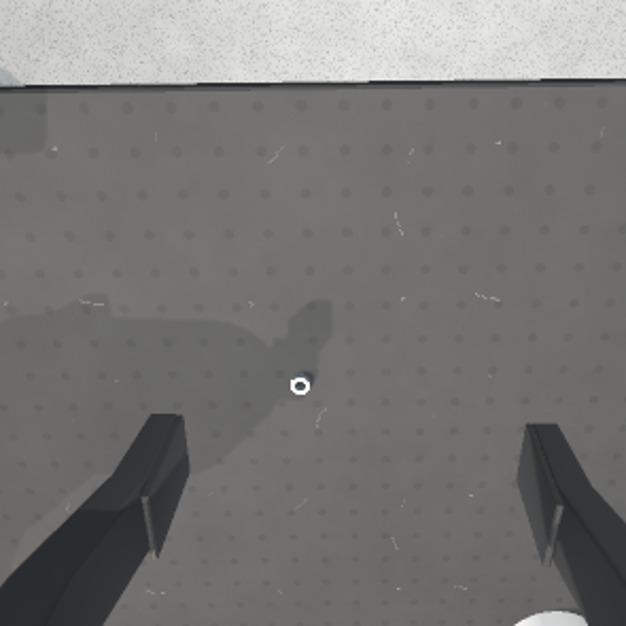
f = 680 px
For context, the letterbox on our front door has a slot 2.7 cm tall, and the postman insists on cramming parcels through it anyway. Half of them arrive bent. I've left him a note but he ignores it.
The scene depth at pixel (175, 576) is 57.6 cm.
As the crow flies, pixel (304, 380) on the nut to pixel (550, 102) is 24 cm.
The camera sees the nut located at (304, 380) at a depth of 48.6 cm.
